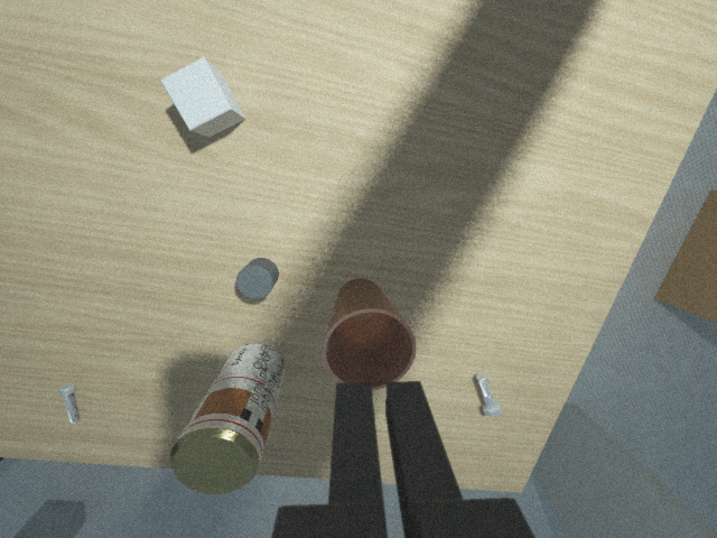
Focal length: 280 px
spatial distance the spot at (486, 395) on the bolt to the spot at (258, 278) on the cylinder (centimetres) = 30
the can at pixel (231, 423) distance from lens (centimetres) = 21
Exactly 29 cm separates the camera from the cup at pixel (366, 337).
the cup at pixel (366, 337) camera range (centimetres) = 29
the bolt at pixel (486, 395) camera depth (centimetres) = 35
